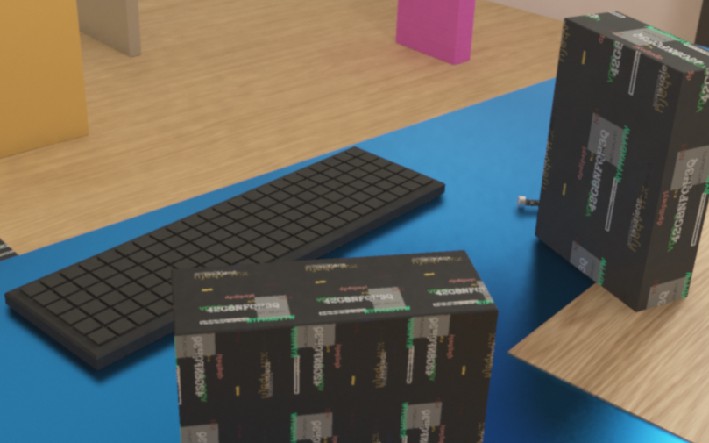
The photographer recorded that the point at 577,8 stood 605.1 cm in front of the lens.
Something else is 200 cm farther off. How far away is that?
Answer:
805.1 cm
